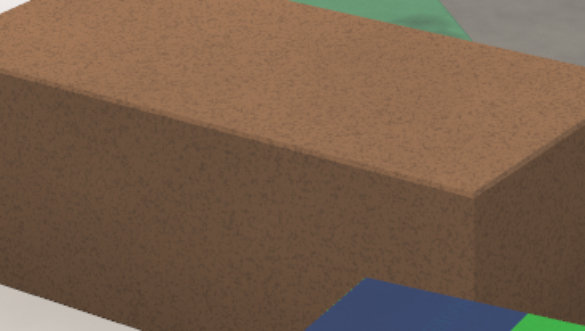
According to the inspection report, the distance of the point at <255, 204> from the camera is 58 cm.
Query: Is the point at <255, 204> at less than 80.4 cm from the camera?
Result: Yes
